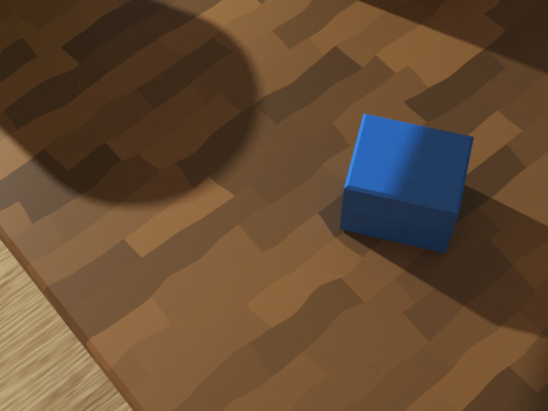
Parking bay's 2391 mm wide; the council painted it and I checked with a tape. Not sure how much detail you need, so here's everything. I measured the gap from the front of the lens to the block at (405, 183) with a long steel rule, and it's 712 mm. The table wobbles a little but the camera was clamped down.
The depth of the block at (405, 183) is 712 mm.
